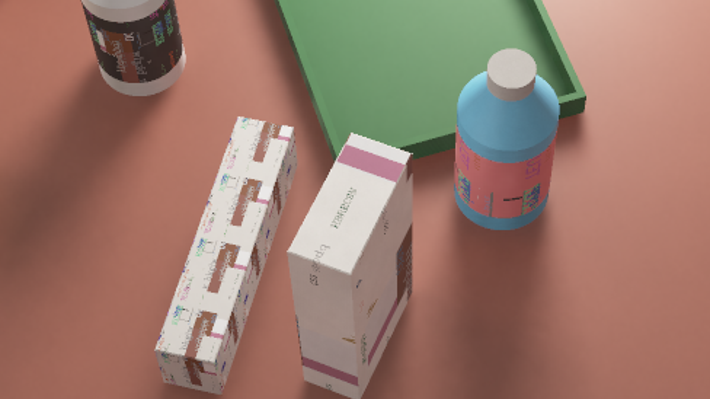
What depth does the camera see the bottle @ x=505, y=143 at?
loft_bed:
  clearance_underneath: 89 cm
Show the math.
Real size ~ 6.2 cm
Edge pixels: (457, 133), (555, 145)
Size in the image = sqrt((555 - 457)**2 + (145 - 133)**2) = 99 px
Focal length ~ 1630 px
Distance = focal length * real size / size in the image = 1630 * 6.2 / 99 = 102.1 cm
